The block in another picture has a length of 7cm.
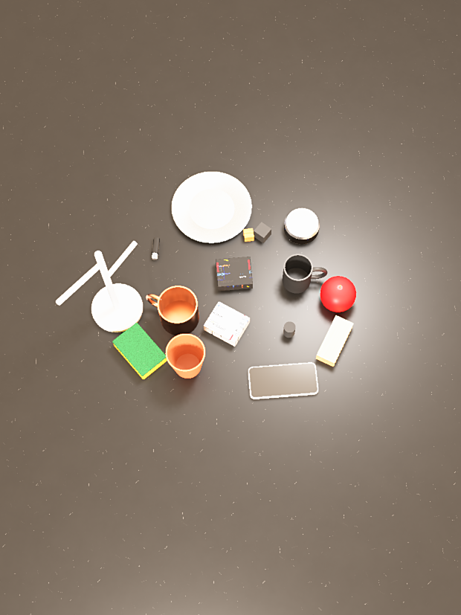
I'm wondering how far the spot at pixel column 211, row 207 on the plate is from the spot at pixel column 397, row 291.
Approx. 50cm.

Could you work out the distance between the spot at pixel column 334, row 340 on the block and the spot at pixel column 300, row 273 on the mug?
Approx. 19cm.

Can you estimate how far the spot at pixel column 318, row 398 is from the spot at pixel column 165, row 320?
Approx. 39cm.

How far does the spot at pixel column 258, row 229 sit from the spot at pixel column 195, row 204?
Approx. 18cm.

